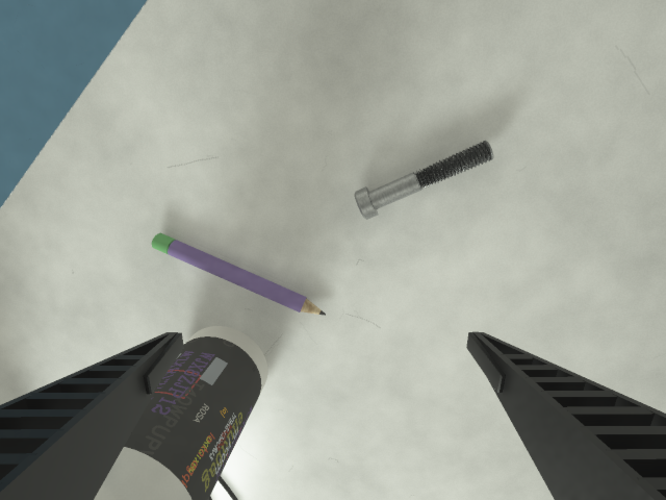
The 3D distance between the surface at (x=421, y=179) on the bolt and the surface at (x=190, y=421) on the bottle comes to 7.1 inches.
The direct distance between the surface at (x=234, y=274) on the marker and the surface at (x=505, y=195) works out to 7 inches.
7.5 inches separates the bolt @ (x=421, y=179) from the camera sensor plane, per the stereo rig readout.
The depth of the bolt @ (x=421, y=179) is 7.5 inches.
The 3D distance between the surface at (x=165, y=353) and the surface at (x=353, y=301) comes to 5.8 inches.
